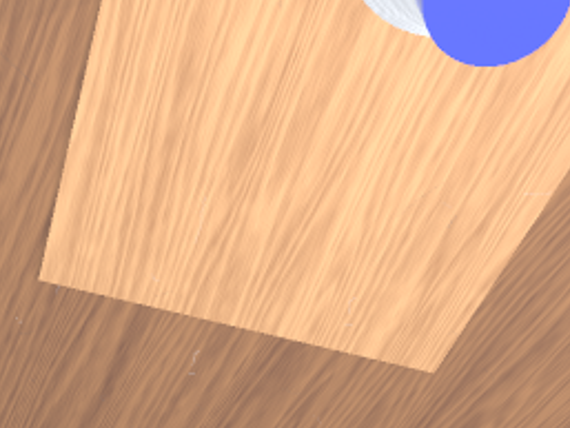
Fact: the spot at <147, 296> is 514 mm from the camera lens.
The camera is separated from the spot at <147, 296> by 514 mm.
